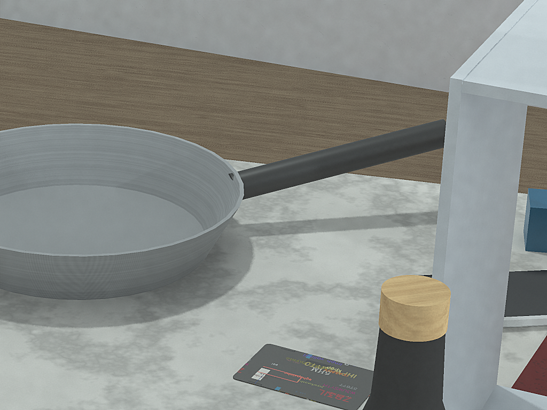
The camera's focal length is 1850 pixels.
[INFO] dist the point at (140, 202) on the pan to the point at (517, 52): 498 millimetres
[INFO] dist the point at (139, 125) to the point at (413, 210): 2697 millimetres
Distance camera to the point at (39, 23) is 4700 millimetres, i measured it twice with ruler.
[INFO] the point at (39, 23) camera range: 4700 millimetres
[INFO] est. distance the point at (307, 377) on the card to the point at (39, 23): 3610 millimetres
